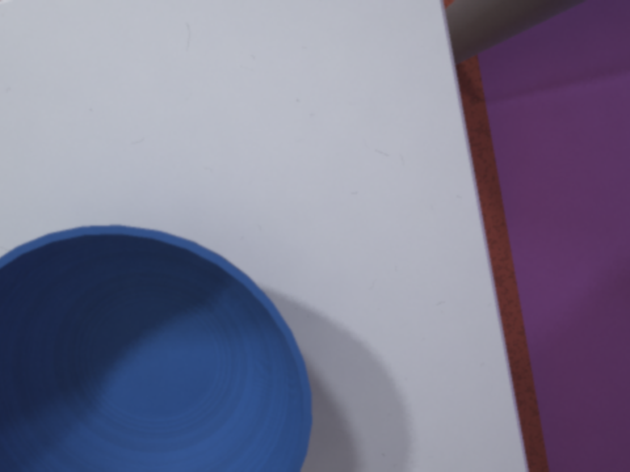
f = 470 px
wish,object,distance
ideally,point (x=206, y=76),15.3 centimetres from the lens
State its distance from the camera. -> 19.2 centimetres
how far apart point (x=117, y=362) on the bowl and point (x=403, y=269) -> 13.5 centimetres
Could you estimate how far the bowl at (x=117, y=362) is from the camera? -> 20.7 centimetres
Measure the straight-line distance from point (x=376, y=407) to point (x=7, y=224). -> 18.5 centimetres
